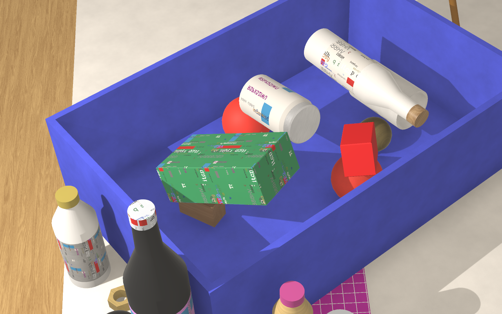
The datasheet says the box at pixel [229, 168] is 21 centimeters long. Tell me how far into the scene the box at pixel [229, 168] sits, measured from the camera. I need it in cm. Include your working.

Actual span ≈ 21.0 cm (given)
Opposite edges: (157, 172), (299, 167)
Span in pixels = √((299 − 157)² + (172 − 167)²) = 142 px
Focal length ≈ 840 px
Depth = focal length × actual span / span in pixels = 840 × 21.0 / 142 = 124.2 cm
